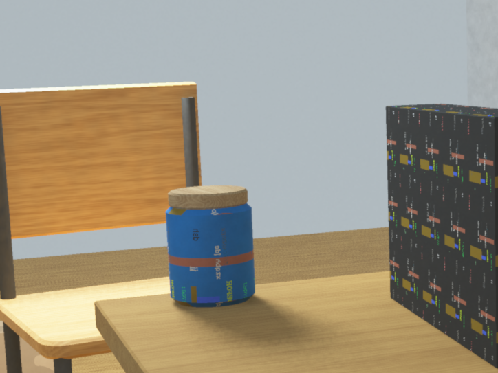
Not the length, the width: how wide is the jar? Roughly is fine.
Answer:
approx. 8cm
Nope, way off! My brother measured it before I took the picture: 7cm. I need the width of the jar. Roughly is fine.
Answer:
7cm
